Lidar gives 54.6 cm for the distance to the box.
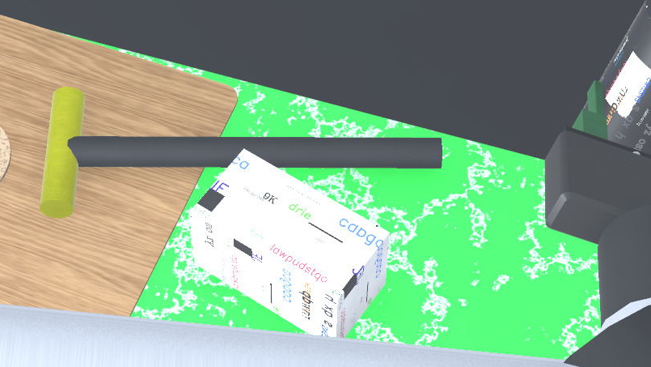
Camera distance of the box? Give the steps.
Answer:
Depth ≈ 54.6 cm (given)
Answer: 54.6 cm
